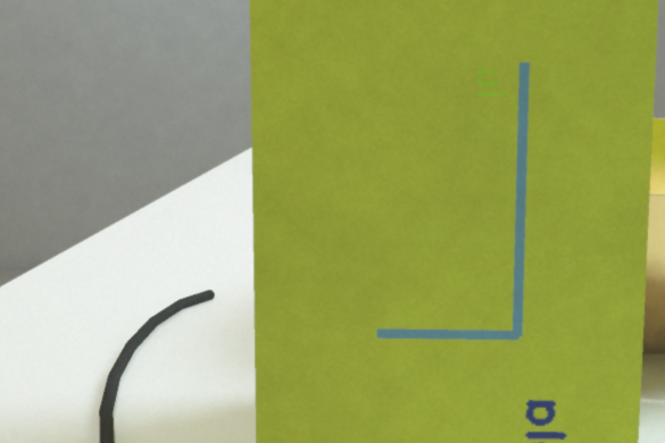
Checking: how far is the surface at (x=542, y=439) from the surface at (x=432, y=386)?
approx. 0.021 m
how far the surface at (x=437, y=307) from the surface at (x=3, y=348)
approx. 0.271 m
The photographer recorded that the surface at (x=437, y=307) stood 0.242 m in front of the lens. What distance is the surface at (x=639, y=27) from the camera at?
approx. 0.231 m
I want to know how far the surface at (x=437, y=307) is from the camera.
0.242 m
